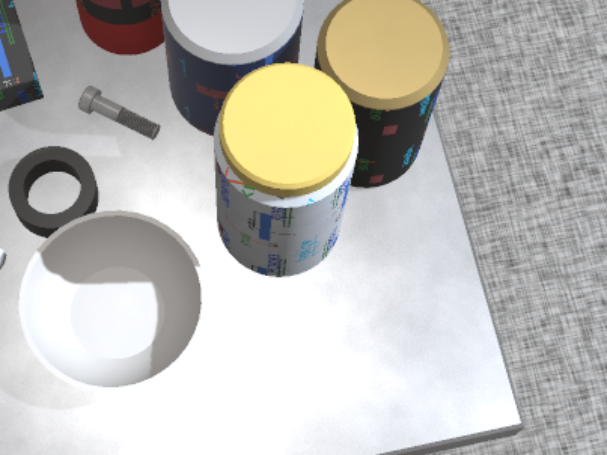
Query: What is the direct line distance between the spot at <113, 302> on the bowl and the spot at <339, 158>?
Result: About 0.184 meters
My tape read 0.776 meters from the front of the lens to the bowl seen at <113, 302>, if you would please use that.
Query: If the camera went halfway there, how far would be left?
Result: 0.388 meters
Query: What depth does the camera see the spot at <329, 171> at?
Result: About 0.654 meters
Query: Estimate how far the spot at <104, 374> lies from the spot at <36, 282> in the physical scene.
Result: About 0.063 meters
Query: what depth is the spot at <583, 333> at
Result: About 1.439 meters
